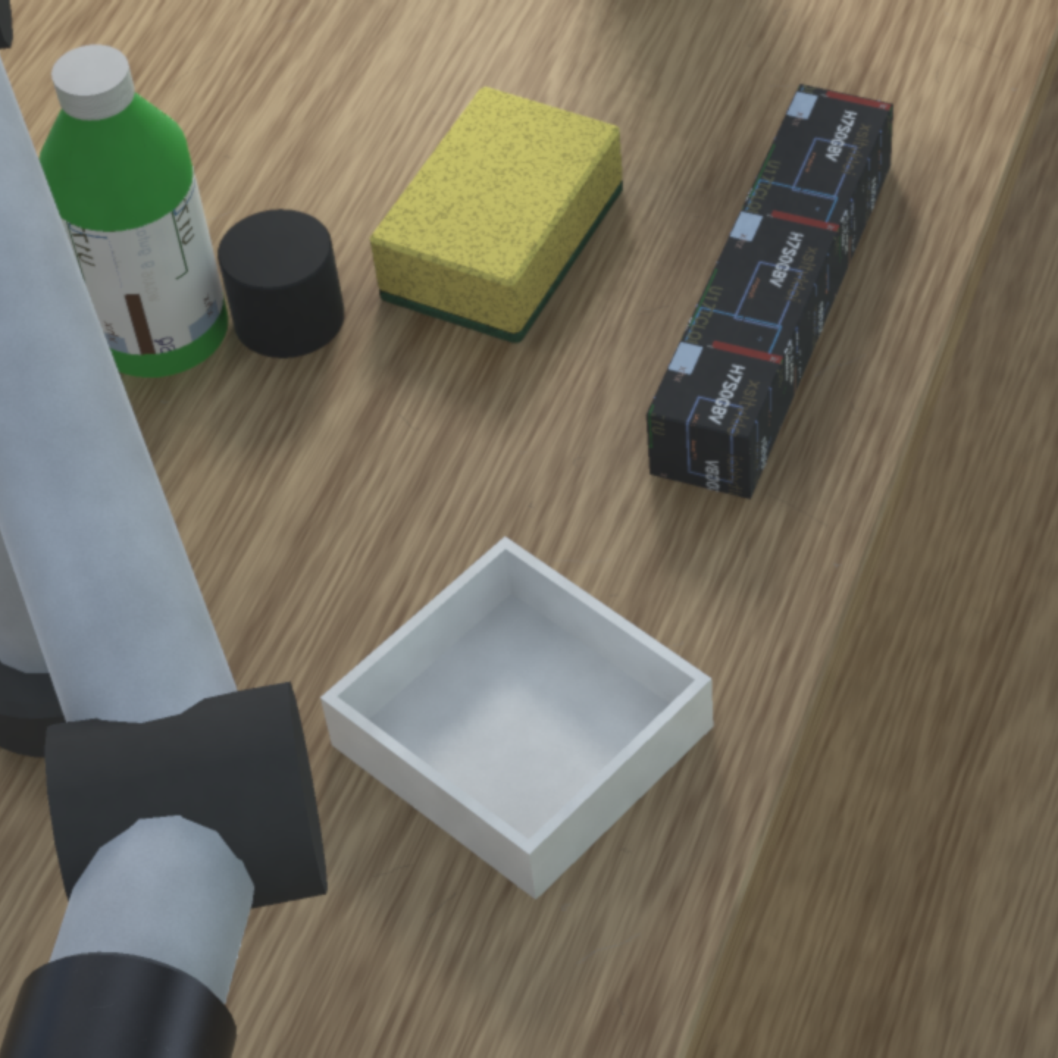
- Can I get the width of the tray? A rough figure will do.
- approximately 11 cm
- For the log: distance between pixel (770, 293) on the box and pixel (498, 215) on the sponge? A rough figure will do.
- approximately 13 cm
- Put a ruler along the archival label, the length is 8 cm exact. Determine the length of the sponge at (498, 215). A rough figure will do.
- approximately 12 cm
